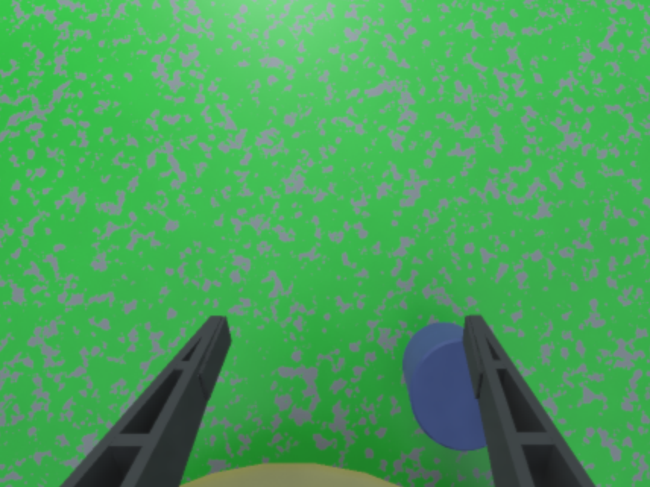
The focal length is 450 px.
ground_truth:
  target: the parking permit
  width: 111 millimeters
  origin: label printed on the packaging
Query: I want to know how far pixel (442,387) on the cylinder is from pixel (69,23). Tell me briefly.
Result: Straight-line distance, pixel (442,387) on the cylinder to pixel (69,23): 226 millimeters.
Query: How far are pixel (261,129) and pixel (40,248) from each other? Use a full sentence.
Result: The vector from pixel (261,129) to pixel (40,248) has a length of 107 millimeters.
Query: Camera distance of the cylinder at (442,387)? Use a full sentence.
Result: The cylinder at (442,387) sits 143 millimeters from the camera.
